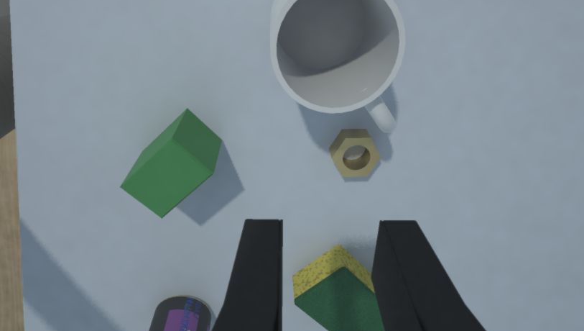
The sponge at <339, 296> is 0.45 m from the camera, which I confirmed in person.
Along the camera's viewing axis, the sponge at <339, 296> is 0.45 m out.
